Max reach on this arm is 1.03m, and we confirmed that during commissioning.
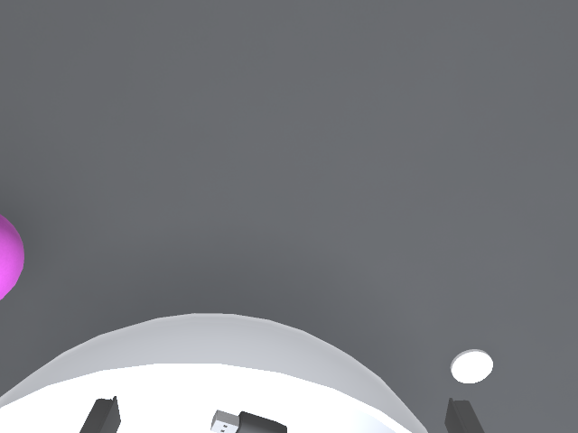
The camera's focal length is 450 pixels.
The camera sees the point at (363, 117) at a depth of 0.17m.
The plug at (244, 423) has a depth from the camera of 0.22m.
